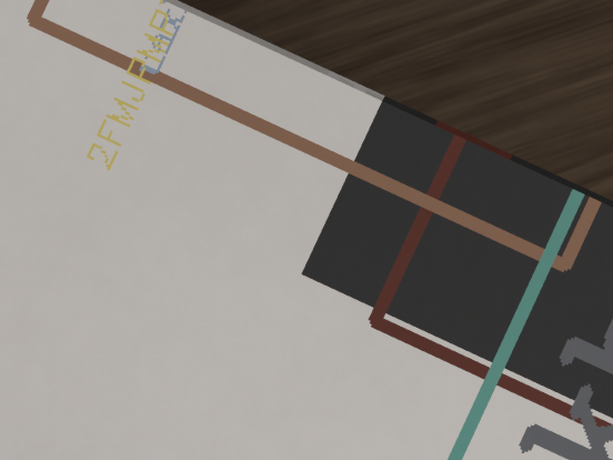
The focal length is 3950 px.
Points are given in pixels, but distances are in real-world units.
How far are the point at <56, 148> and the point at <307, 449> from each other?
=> 4.8 cm
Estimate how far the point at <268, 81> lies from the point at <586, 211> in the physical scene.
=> 4.2 cm
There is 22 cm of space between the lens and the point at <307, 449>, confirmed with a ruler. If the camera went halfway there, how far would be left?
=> 11 cm
